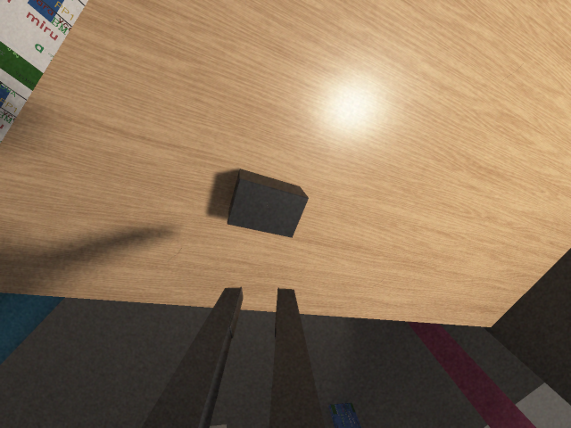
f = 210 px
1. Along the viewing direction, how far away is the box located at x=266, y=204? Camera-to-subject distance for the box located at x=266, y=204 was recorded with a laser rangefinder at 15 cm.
15 cm.
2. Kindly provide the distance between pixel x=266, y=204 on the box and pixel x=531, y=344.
About 47.5 cm.
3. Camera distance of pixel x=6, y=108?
About 12.3 cm.
